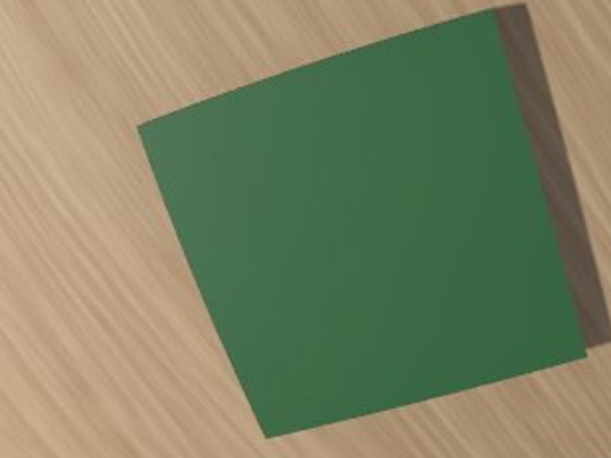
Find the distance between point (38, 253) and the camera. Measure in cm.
The camera is 20.4 cm from point (38, 253).

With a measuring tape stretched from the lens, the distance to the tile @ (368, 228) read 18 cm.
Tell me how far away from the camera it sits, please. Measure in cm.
It's 18 cm, as stated.

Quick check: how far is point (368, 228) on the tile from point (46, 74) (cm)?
Straight line: 9.3 cm.

